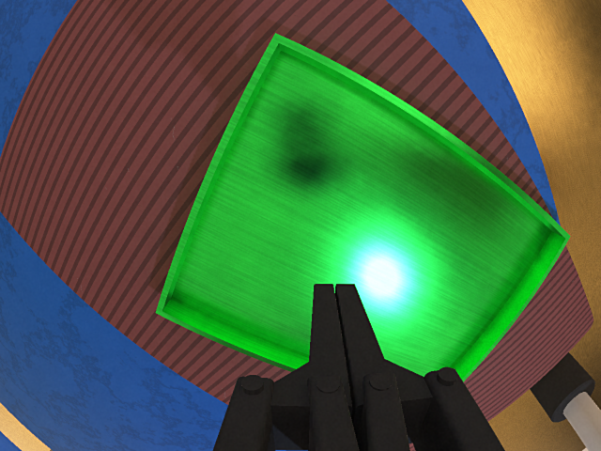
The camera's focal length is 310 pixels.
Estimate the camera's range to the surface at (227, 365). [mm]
256 millimeters

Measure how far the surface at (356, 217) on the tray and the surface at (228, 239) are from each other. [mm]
90 millimeters

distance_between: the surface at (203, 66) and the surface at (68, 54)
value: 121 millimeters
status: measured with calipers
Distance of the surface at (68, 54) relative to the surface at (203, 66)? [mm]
121 millimeters

